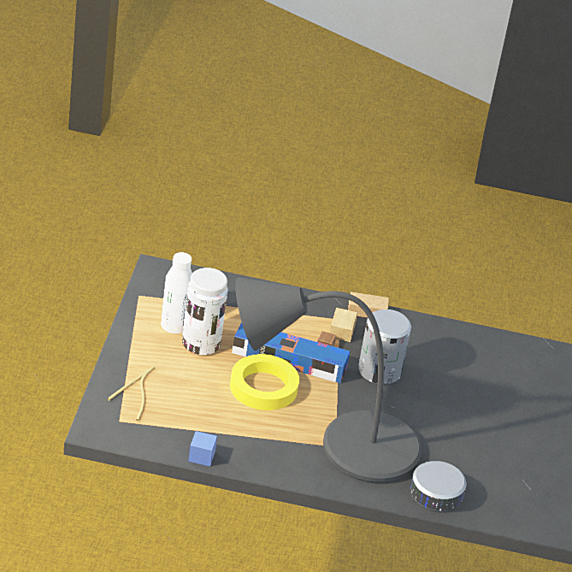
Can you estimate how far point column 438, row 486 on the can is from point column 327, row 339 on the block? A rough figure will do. approx 39 centimetres
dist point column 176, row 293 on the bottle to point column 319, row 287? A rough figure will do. About 165 centimetres apart.
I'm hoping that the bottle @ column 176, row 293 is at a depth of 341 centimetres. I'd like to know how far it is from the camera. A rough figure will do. I'd say 336 centimetres.
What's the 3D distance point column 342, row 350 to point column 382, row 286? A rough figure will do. Straight line: 166 centimetres.
